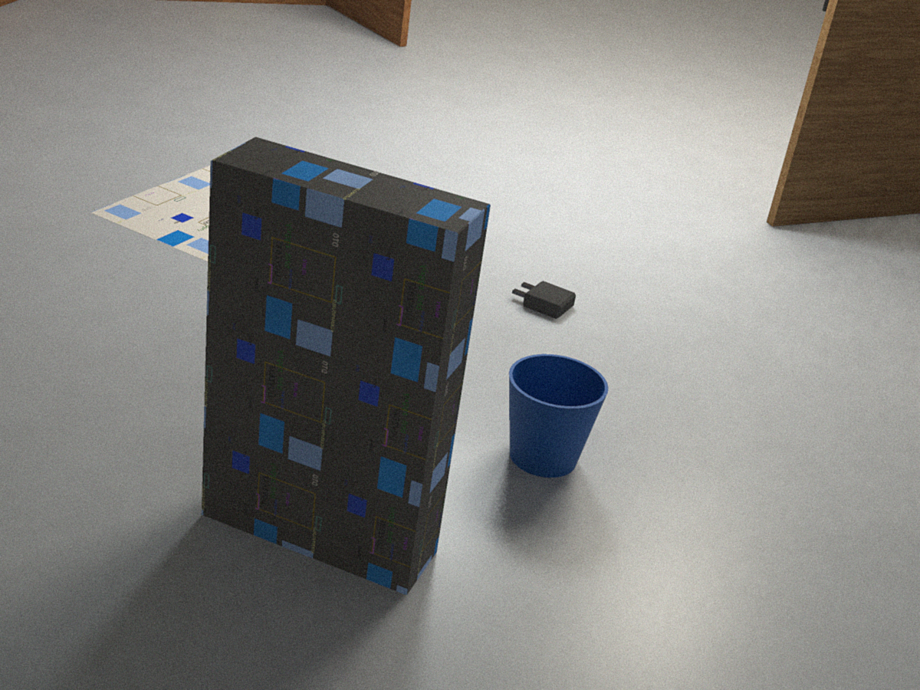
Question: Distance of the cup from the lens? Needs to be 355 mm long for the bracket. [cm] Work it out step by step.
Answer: Real size ~ 11.0 cm
Opposite edges: (558, 355), (558, 476)
Size in the image = 476 - 355 = 121 px
Focal length ~ 1190 px
Depth = focal length * real size / size in the image = 1190 * 11.0 / 121 = 108.2 cm
